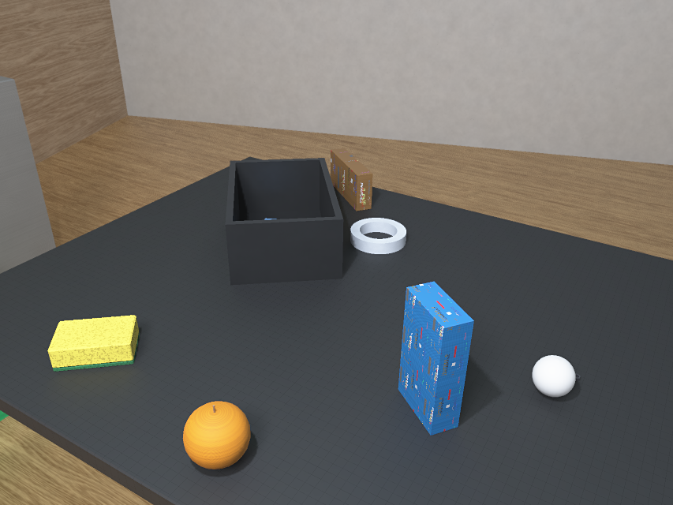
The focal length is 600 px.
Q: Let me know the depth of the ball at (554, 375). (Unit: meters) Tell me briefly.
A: It's 0.8 meters away.
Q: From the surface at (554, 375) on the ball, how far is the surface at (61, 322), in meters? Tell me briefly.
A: Close to 0.712 meters.
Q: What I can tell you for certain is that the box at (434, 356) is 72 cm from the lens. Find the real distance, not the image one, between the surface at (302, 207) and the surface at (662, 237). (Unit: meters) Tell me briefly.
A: It comes to 2.669 meters.
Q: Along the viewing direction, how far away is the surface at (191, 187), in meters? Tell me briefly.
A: 1.451 meters from the camera.
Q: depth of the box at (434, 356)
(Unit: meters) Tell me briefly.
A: Depth: 0.72 meters.
